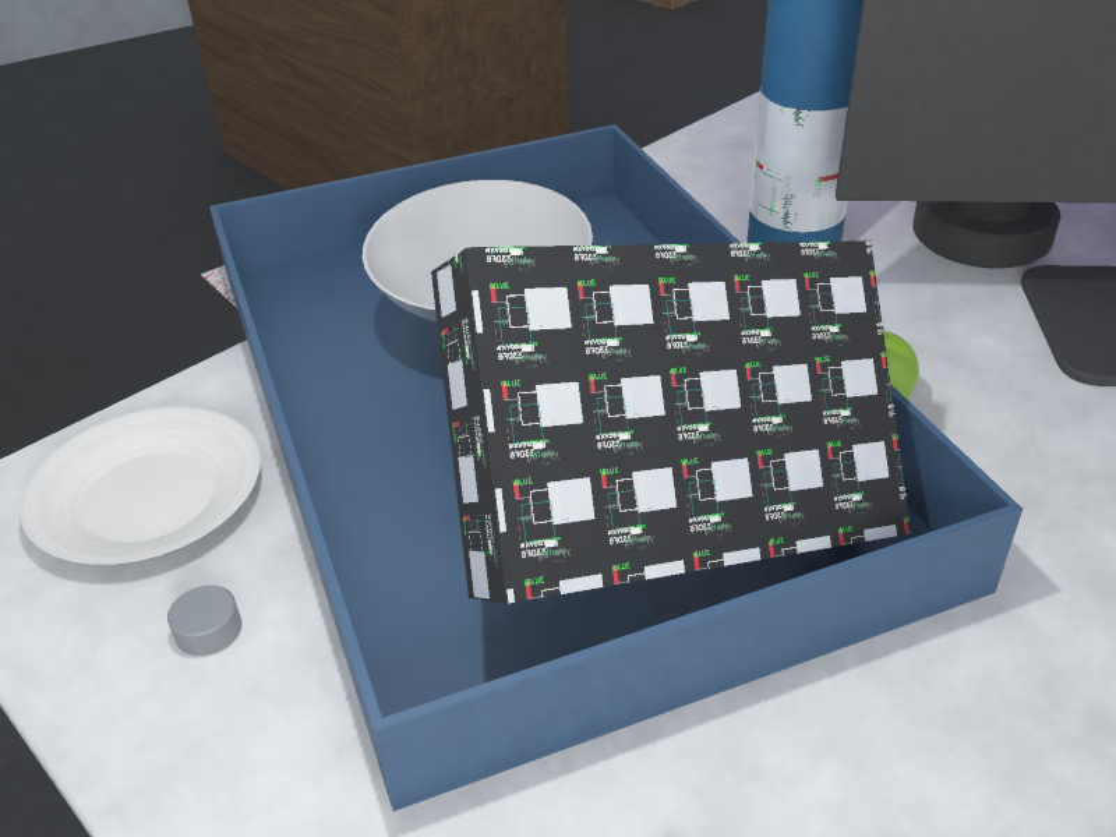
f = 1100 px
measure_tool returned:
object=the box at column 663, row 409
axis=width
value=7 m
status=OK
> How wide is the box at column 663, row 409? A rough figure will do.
7 m can't be right. It looks like about 7 in.
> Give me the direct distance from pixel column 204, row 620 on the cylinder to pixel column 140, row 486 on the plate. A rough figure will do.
About 7 in apart.
